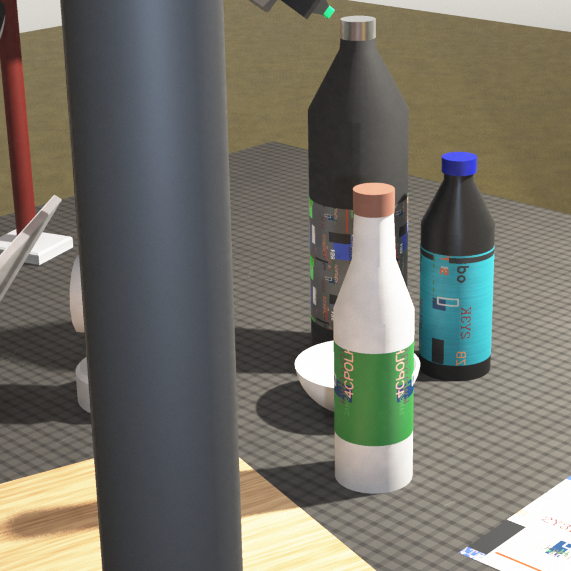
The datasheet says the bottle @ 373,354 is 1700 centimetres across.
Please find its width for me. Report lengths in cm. It looks closer to 5.9 centimetres, so I'd double-check that 1700 centimetres.
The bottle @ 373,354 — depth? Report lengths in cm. 102.8 centimetres
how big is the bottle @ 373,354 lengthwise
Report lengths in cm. 23.5 centimetres
